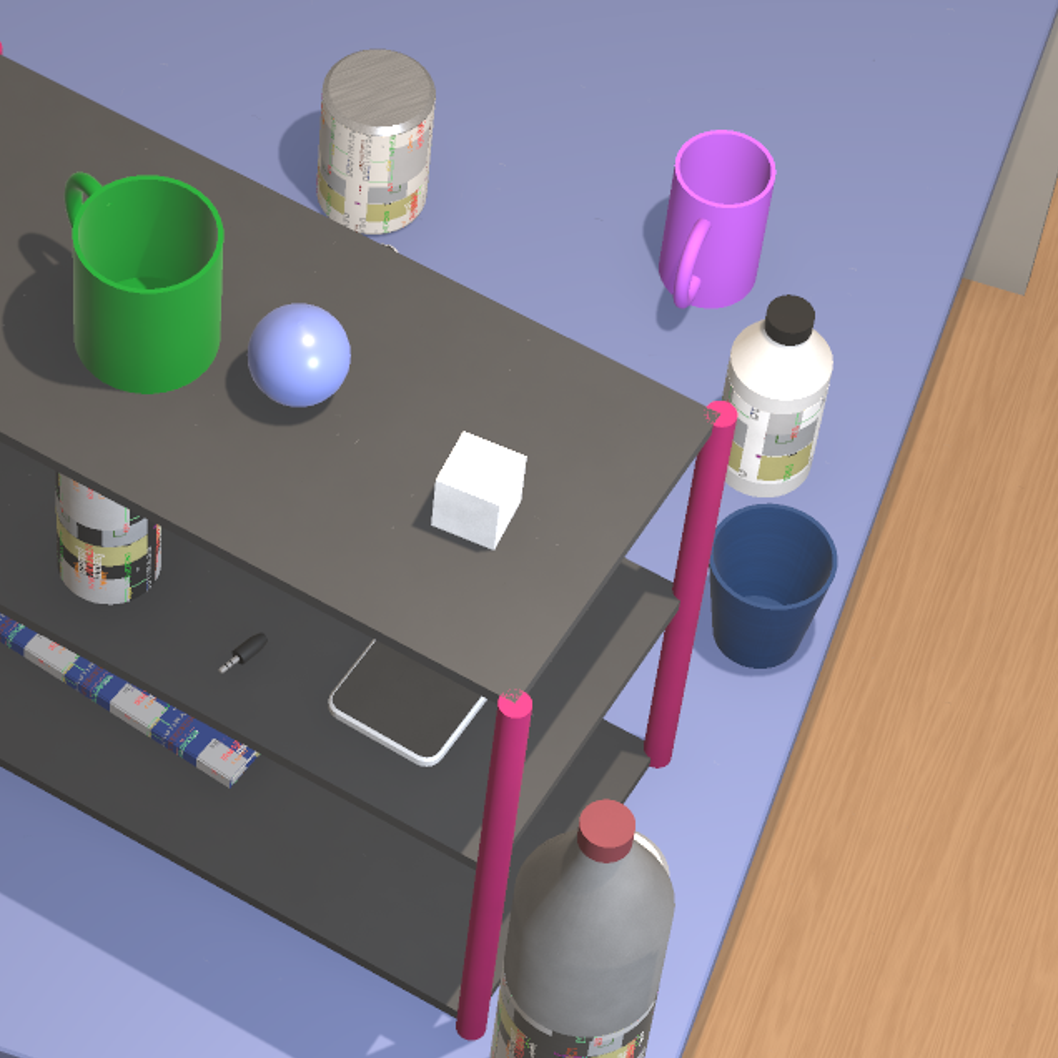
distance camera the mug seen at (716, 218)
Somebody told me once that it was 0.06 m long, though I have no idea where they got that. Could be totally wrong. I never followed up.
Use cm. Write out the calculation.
Physical span ≈ 11.7 cm
Edge pixels: (702, 307), (731, 131)
Span in pixels = √((731 − 702)² + (307 − 131)²) = 178 px
Focal length ≈ 4520 px
Distance = focal length × physical span / span in pixels = 4520 × 11.7 / 178 = 297.1 cm
